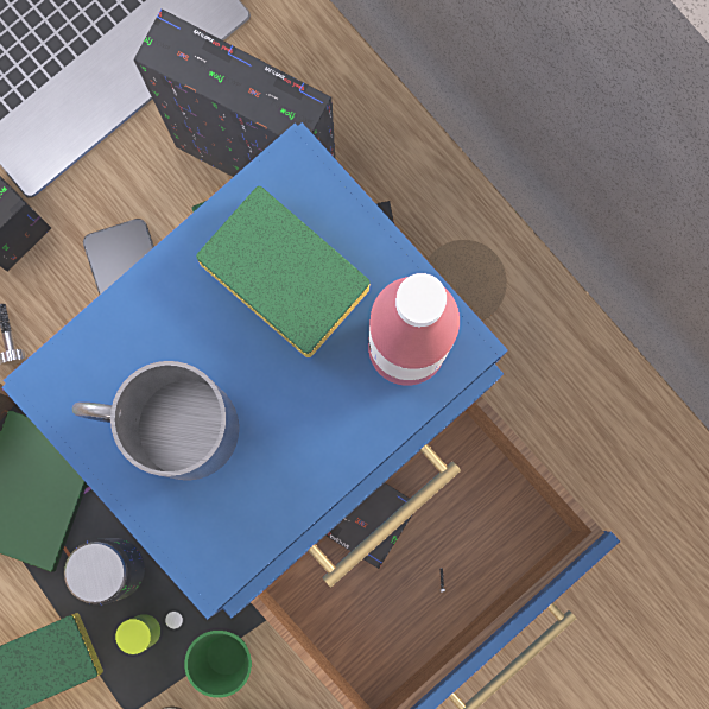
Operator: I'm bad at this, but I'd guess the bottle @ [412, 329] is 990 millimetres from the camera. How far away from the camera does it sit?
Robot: 842 millimetres
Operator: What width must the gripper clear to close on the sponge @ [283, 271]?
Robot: 75 millimetres
